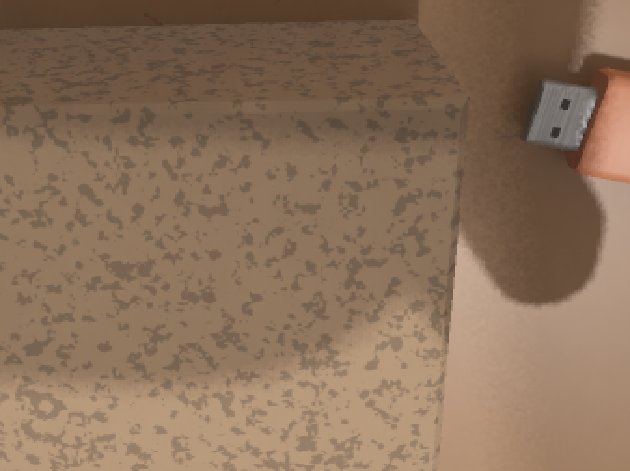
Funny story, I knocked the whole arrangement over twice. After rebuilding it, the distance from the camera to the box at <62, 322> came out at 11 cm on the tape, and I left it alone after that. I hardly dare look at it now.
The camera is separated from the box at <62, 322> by 11 cm.
